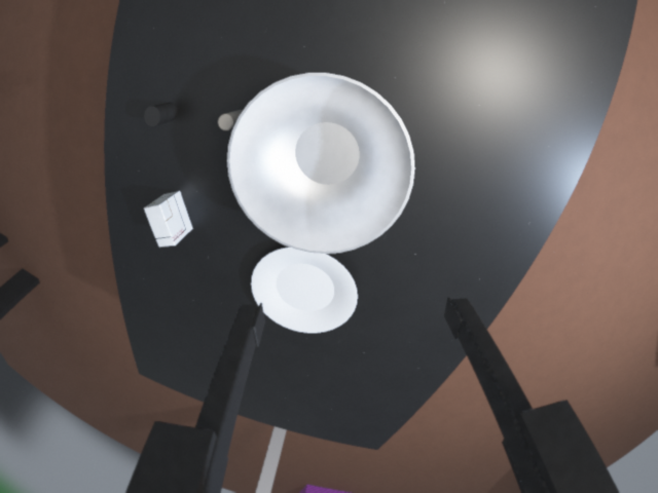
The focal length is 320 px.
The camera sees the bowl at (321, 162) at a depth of 38.8 centimeters.
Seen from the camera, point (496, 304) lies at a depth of 46.4 centimeters.
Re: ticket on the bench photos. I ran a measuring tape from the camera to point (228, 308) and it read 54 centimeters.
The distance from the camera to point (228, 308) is 54 centimeters.
